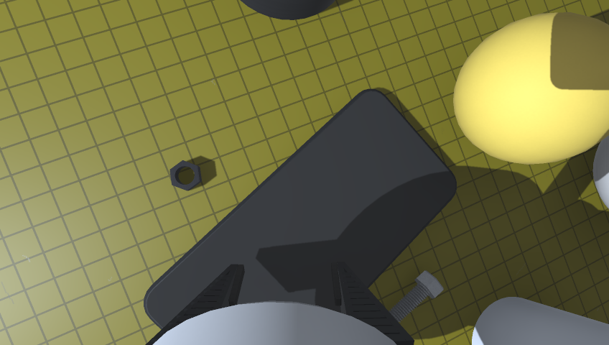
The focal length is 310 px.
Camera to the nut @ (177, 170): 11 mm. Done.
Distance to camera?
11 mm can't be right. It looks like about 148 mm.

